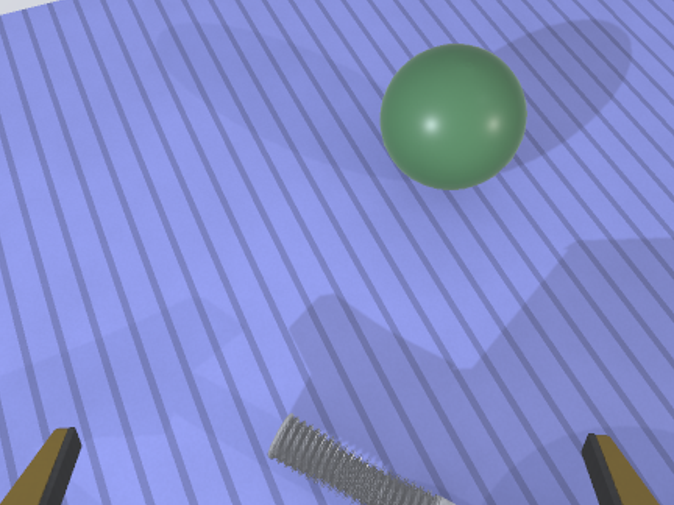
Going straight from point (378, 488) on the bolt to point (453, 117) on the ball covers 9.6 cm.
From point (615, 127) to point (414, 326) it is 10.7 cm.
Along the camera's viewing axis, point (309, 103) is 22.4 cm out.
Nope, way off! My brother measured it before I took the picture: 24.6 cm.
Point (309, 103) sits 24.6 cm from the camera.
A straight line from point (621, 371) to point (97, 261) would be 16.5 cm long.
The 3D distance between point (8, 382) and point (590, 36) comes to 25.3 cm.
